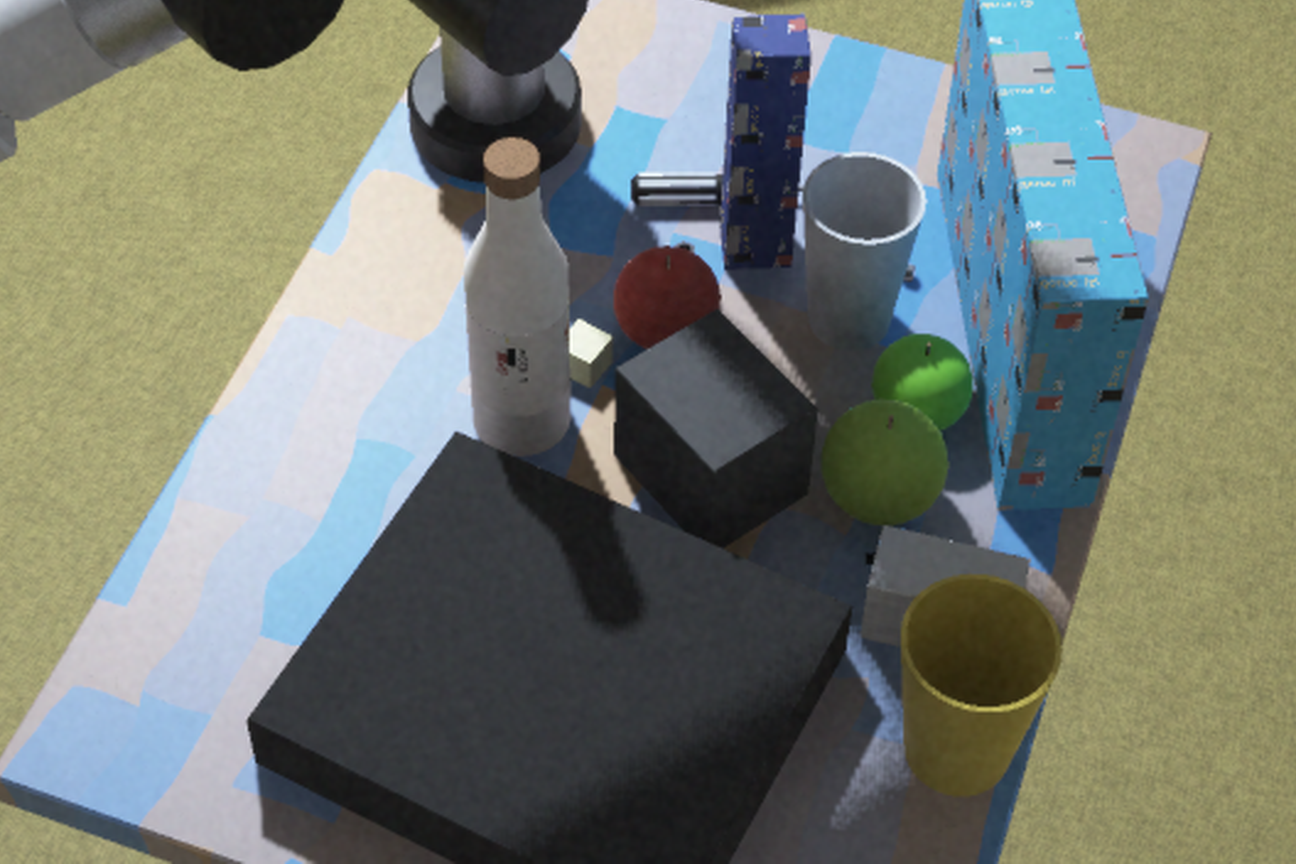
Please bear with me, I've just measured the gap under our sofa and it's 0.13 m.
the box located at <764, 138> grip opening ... 0.05 m
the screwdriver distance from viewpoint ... 1.58 m
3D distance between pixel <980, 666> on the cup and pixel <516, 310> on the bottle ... 0.32 m
